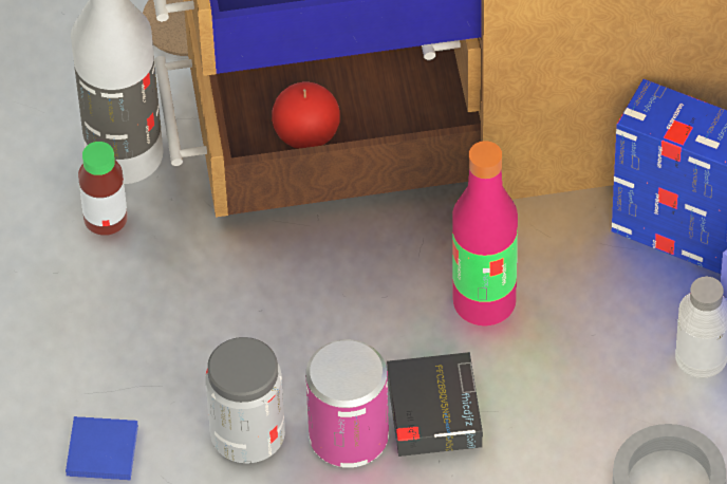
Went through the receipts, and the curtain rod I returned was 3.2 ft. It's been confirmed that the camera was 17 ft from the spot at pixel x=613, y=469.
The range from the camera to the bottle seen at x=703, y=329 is 17 ft.
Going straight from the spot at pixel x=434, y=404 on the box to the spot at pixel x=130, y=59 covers 2 ft.
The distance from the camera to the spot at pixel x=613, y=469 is 17 ft.
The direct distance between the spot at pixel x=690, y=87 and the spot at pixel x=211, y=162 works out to 2 ft.
